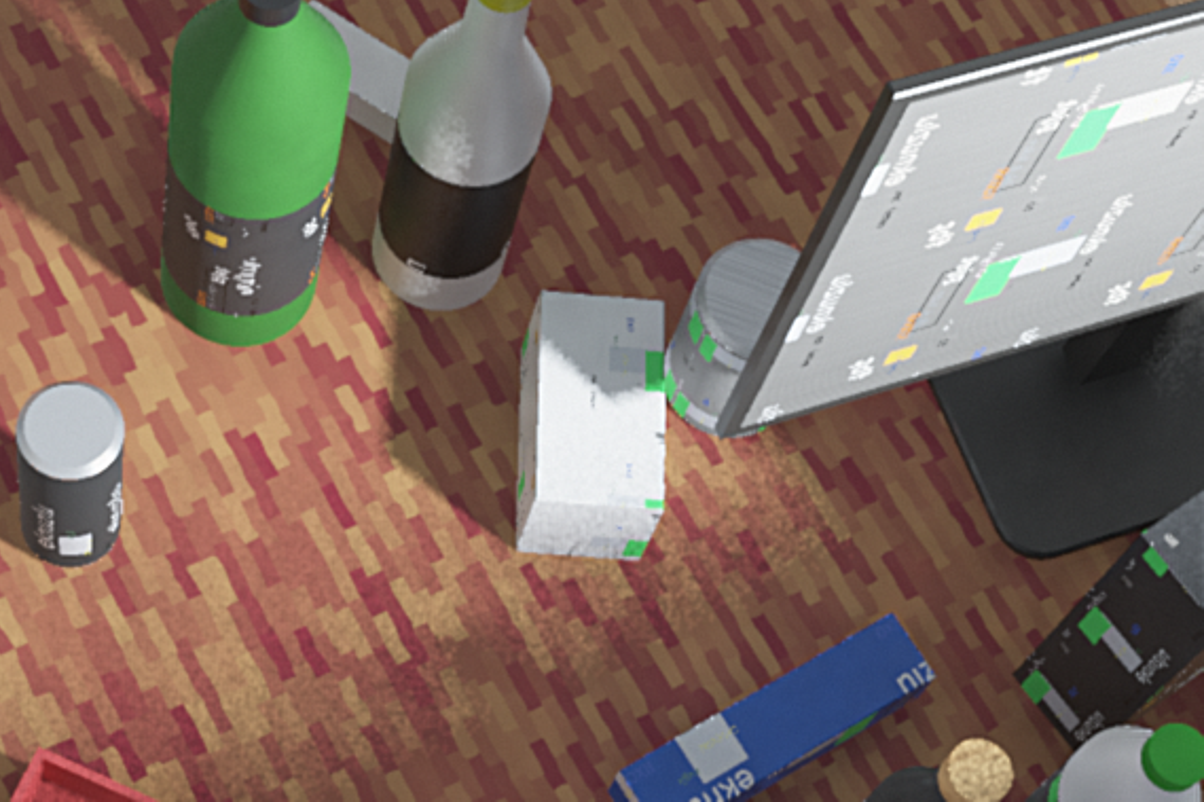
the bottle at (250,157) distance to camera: 139 centimeters
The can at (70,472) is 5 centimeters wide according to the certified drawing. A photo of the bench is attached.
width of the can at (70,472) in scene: 5 centimeters
